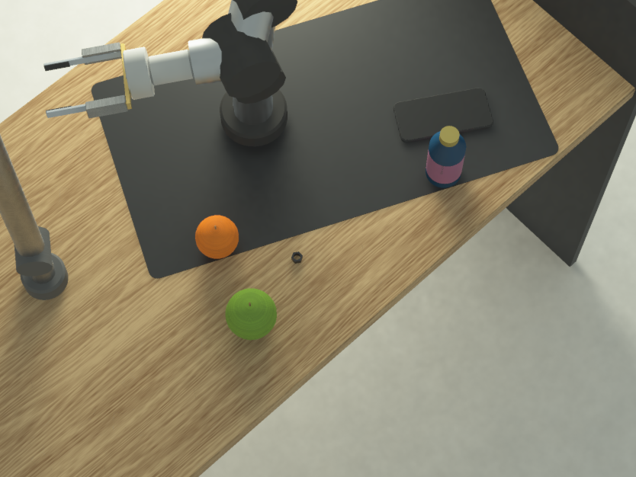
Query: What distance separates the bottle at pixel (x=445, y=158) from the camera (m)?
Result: 2.24
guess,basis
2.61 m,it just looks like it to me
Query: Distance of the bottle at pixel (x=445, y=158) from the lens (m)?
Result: 2.24
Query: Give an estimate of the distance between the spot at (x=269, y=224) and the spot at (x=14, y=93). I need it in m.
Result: 1.18
